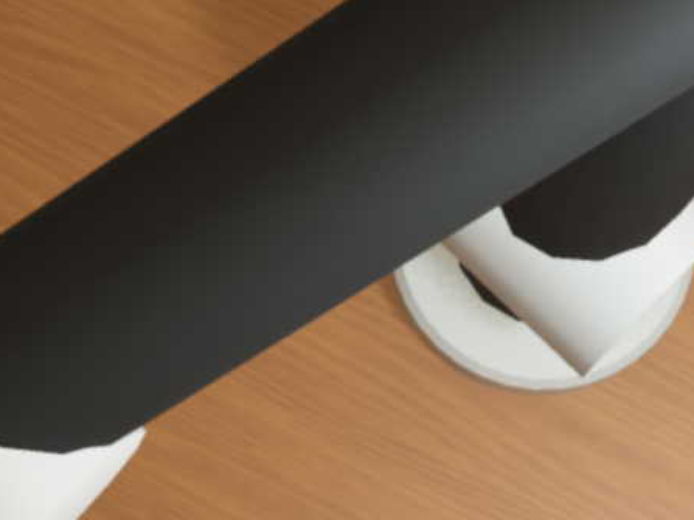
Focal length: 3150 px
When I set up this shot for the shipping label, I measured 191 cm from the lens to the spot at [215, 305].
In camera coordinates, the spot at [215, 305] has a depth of 191 cm.
